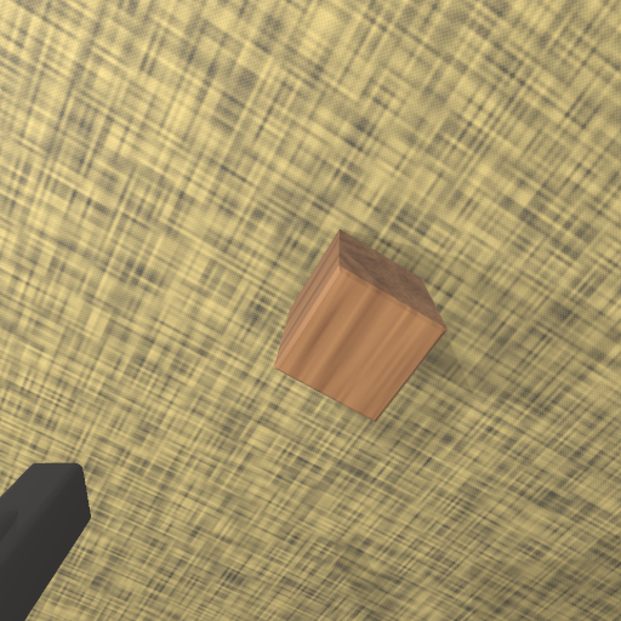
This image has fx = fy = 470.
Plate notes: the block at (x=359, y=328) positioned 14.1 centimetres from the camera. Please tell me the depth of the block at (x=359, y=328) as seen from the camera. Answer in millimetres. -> 141 millimeters.
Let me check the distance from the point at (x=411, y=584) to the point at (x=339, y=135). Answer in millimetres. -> Approx. 232 millimeters.
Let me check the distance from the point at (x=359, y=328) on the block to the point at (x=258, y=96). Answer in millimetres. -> Approx. 92 millimeters.
